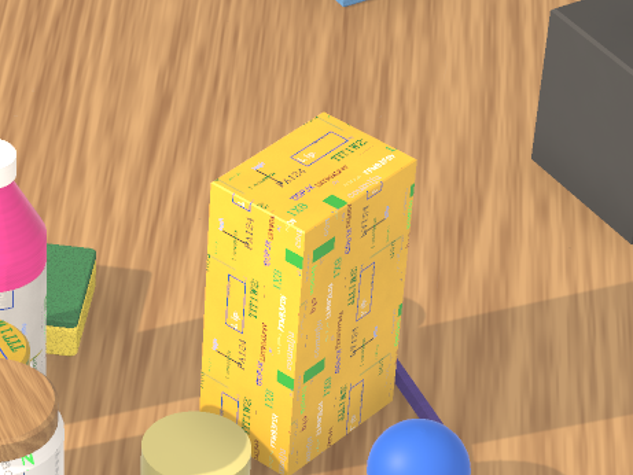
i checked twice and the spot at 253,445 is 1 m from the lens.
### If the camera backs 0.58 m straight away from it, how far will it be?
1.58 m

